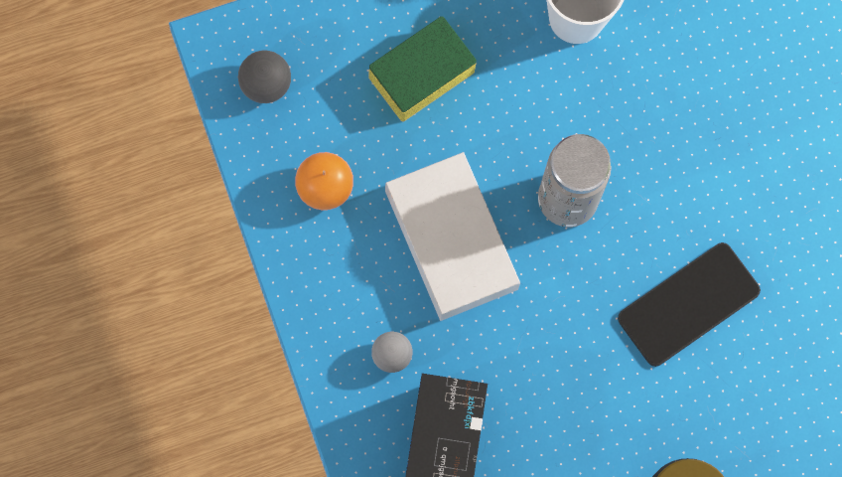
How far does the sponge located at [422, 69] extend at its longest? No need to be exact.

10 centimeters.

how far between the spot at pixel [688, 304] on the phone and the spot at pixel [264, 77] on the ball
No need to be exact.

51 centimeters.

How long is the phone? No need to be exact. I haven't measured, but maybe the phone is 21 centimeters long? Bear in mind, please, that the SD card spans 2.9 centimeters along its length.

15 centimeters.

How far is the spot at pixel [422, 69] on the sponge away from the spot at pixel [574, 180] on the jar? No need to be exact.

24 centimeters.

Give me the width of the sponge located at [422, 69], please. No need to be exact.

7 centimeters.

